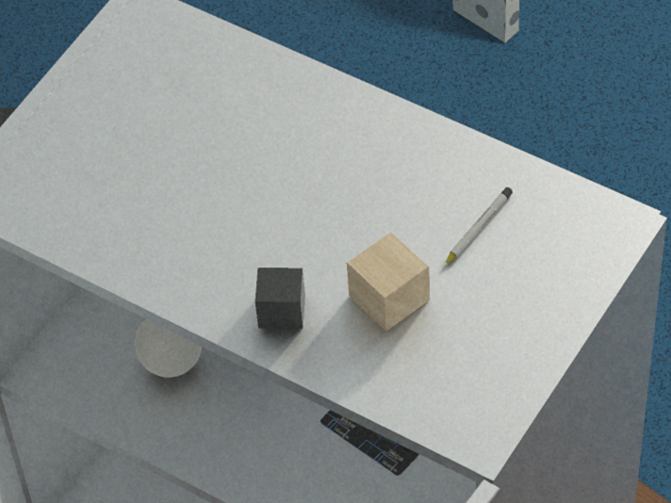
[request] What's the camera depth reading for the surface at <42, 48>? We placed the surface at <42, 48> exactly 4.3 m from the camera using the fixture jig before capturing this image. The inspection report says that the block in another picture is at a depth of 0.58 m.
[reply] 4.3 m
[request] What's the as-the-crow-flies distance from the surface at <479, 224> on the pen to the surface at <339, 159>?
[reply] 0.14 m
